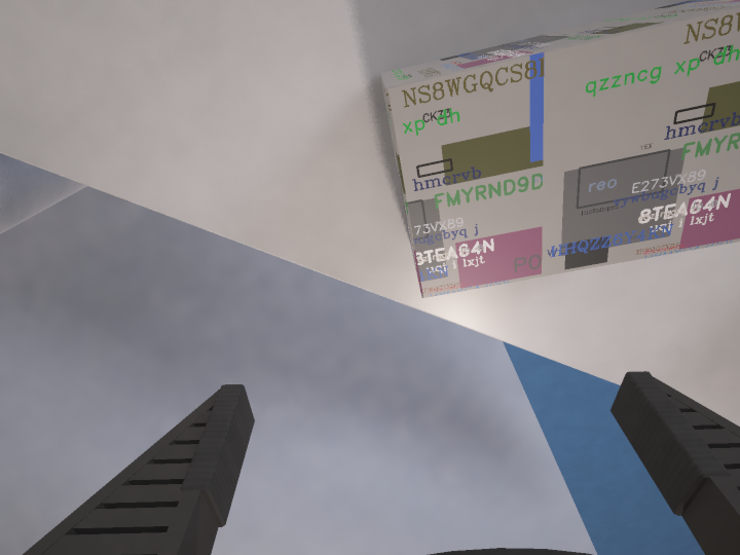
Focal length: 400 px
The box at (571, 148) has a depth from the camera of 6.3 inches.
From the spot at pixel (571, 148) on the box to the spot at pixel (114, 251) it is 21.9 inches.
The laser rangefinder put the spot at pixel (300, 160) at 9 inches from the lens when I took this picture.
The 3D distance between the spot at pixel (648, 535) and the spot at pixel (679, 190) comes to 94.2 inches.
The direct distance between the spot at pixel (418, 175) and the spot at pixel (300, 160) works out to 3.4 inches.
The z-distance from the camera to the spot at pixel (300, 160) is 9 inches.
